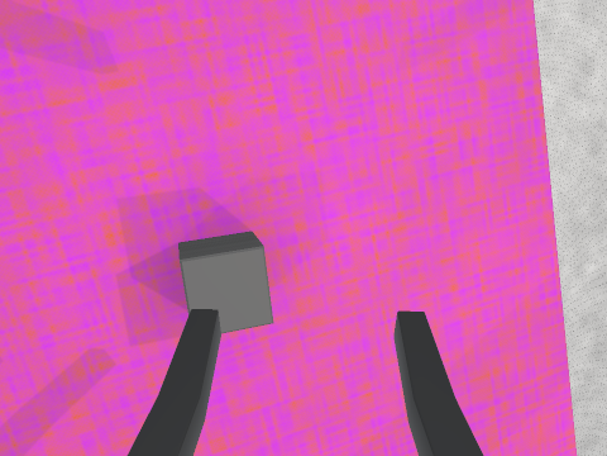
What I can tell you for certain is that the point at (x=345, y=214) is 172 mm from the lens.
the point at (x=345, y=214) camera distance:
172 mm
